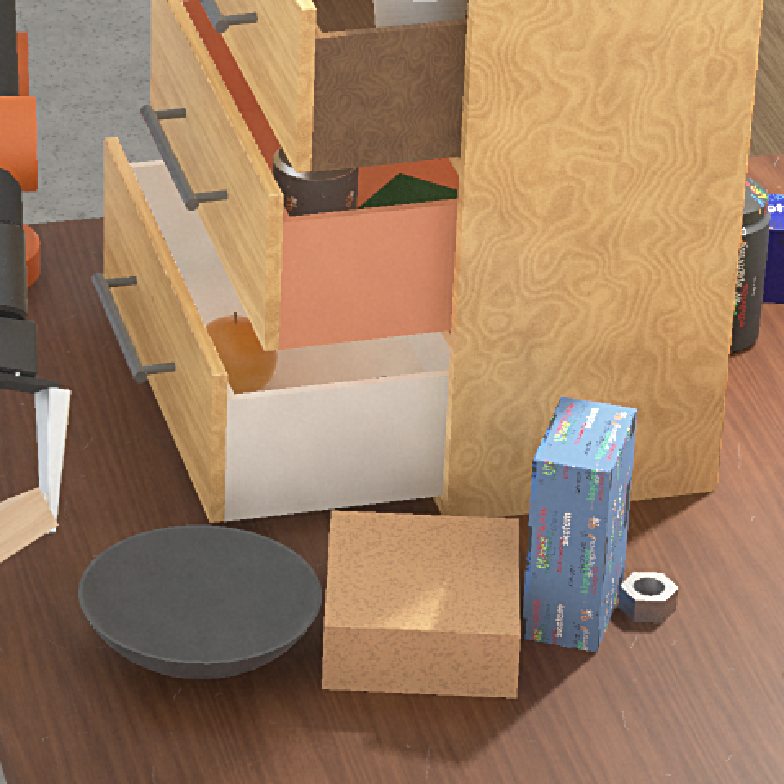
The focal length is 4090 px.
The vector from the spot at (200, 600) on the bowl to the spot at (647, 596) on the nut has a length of 0.34 m.
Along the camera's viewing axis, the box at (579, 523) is 3.04 m out.
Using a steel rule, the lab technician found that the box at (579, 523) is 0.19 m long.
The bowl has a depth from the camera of 3.22 m.
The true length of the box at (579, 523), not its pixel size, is 0.19 m.
